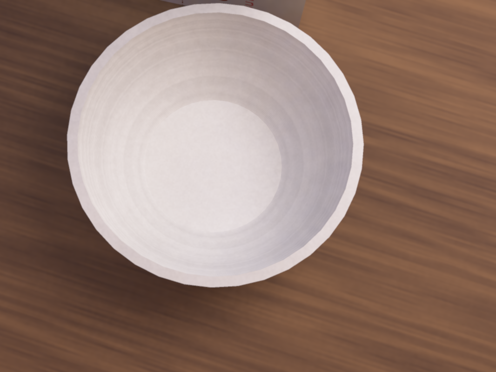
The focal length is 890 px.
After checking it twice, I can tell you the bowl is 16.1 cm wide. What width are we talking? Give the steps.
Real size = 16.1 cm (from the question)
So the width is 16.1 cm.
